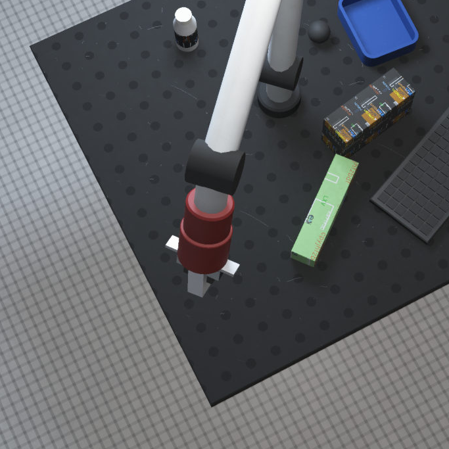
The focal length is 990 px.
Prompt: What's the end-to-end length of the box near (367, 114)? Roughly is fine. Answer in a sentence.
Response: The span of the box near (367, 114) along its longest direction is 18 centimeters.

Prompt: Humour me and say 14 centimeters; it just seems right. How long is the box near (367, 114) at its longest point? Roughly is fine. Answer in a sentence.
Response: The span of the box near (367, 114) along its longest direction is 18 centimeters.

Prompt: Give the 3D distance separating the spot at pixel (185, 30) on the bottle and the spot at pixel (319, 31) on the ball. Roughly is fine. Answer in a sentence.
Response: In the real scene, the spot at pixel (185, 30) on the bottle and the spot at pixel (319, 31) on the ball are separated by 25 centimeters, point to point.

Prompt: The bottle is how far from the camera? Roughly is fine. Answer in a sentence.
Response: The camera is separated from the bottle by 184 centimeters.

